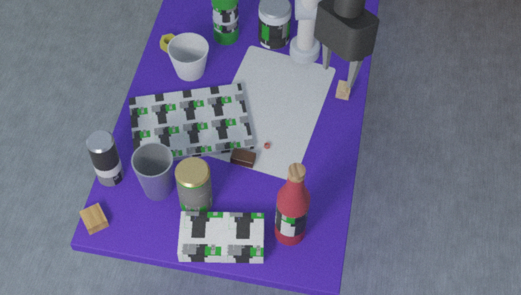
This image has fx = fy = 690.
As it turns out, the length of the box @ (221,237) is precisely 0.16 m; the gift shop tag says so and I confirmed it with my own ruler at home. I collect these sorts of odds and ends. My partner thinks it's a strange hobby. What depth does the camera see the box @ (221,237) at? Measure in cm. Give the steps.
Actual span ≈ 16.0 cm (your figure)
Opposite edges: (179, 236), (263, 238)
Span in pixels = √((263 − 179)² + (238 − 236)²) = 84 px
Distance from the camera = focal length × actual span / span in pixels = 690 × 16.0 / 84 = 131.4 cm
